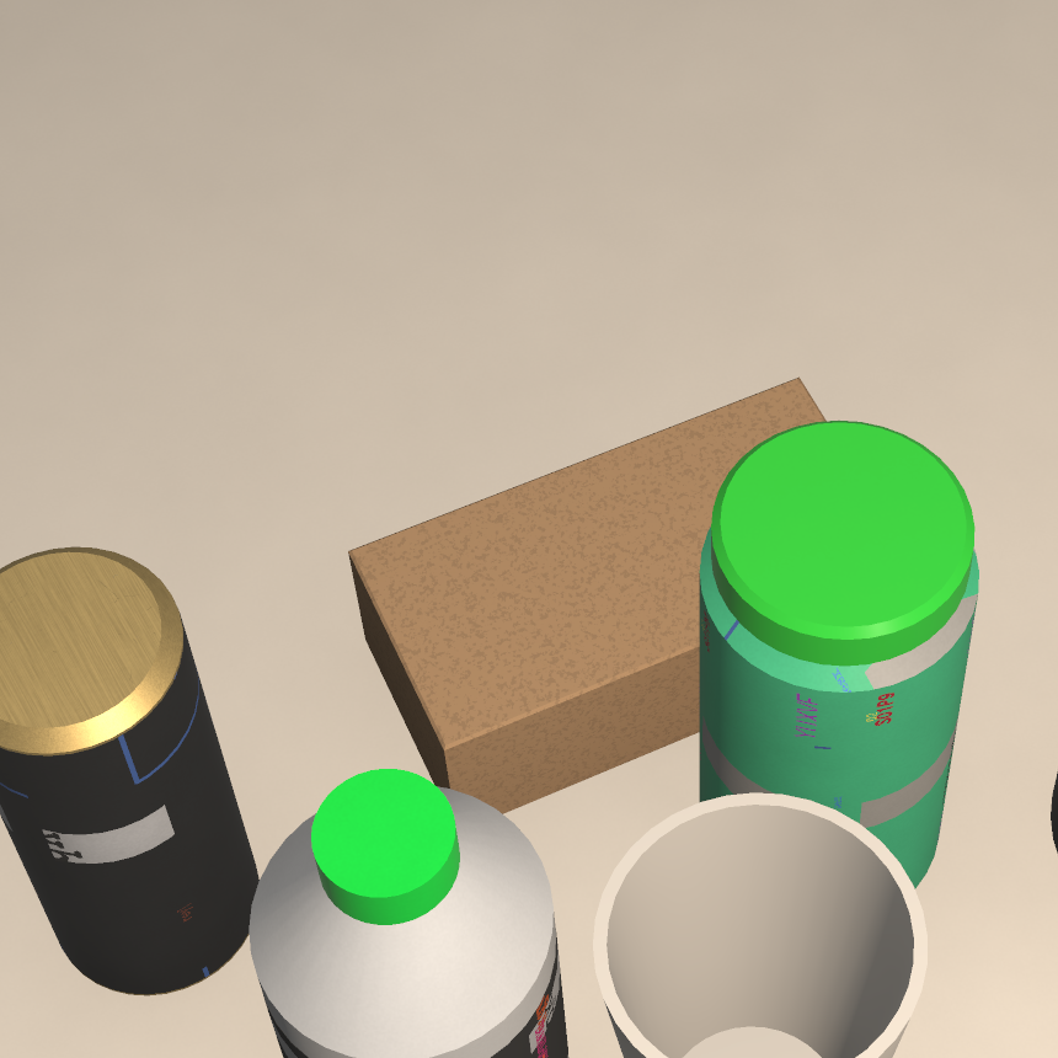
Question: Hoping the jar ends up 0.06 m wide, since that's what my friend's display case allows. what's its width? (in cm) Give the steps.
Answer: Depth ~ 60.4 cm
Endpoints: (700, 624), (966, 667)
Apparent span = sqrt((966 - 700)**2 + (667 - 624)**2) = 269 px
Focal length ~ 2680 px
True span = depth * apparent span / focal length = 60.4 * 269 / 2680 = 6.1 cm
